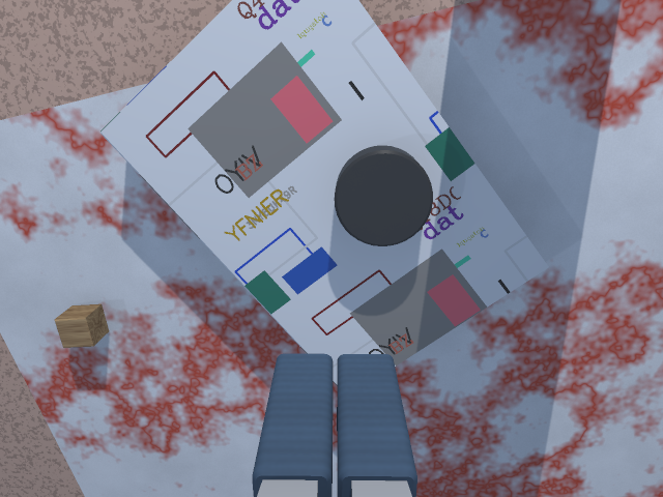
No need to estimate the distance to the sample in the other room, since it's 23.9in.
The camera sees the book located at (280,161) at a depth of 8.9in.
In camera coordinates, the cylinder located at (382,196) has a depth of 8.2in.
